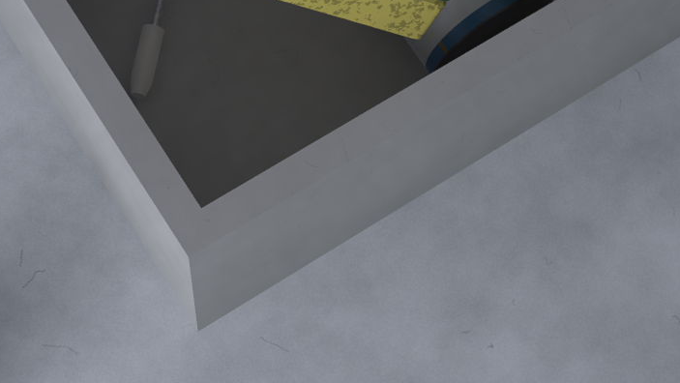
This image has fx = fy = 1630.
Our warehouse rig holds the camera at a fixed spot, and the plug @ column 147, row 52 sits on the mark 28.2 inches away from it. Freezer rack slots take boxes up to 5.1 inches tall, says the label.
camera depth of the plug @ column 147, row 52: 28.2 inches
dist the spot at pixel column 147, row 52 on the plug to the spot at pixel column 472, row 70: 6.7 inches
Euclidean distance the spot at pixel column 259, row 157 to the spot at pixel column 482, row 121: 4.2 inches
